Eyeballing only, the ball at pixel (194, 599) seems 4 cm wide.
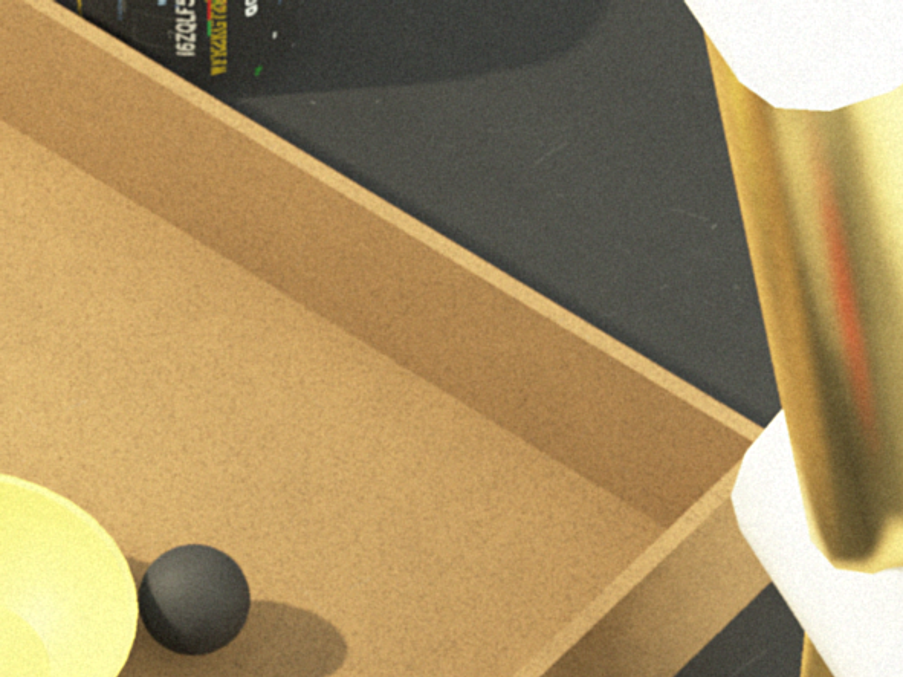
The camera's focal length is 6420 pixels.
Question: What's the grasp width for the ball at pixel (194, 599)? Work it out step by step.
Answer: Depth ≈ 226.8 cm
Opposite edges: (138, 599), (249, 599)
Span in pixels = 249 - 138 = 111 px
Actual span = depth × span in pixels / focal length = 226.8 × 111 / 6420 = 3.9 cm
